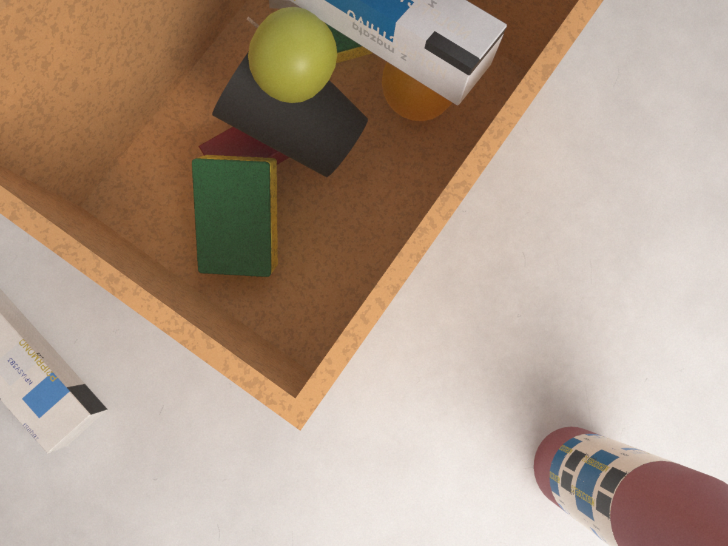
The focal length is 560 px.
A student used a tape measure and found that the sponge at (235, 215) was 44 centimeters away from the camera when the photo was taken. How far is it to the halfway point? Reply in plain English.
Going by the figure you gave, it's 22 centimeters.
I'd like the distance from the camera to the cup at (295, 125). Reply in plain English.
That's 40.9 centimeters.
